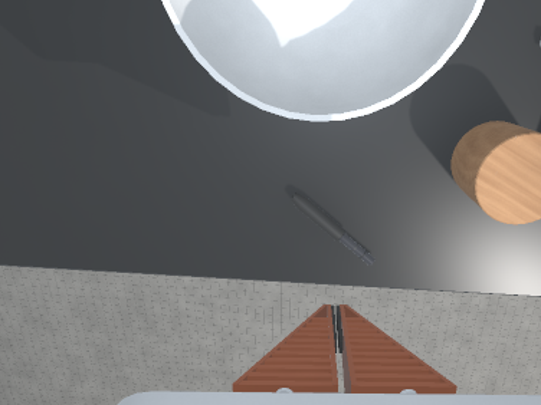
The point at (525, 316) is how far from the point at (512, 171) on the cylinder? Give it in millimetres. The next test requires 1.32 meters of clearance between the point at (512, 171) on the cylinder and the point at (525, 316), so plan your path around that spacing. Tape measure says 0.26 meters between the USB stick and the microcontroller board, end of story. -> 1037
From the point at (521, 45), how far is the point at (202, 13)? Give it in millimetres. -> 172
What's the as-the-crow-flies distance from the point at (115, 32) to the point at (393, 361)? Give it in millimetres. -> 231
